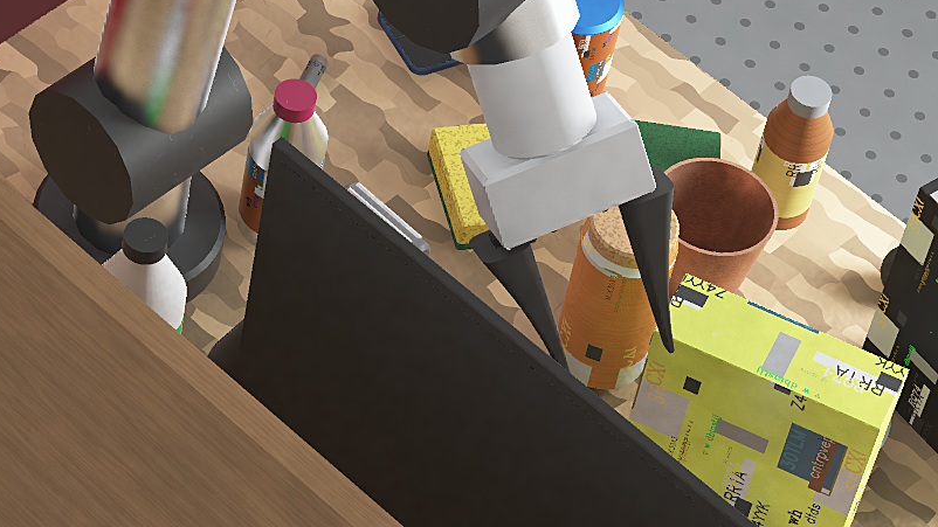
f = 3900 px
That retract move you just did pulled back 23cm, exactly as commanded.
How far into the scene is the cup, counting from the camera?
285cm
